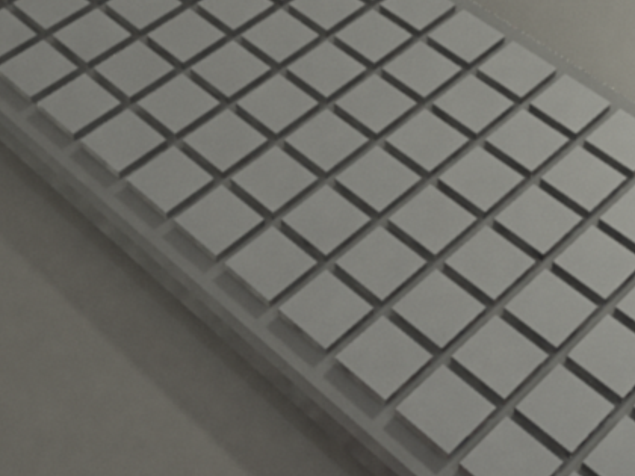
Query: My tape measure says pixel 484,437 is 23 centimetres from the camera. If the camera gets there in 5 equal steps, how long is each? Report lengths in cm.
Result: 4.6
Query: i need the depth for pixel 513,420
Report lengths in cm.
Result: 23.2
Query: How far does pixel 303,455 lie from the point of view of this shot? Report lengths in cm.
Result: 24.2
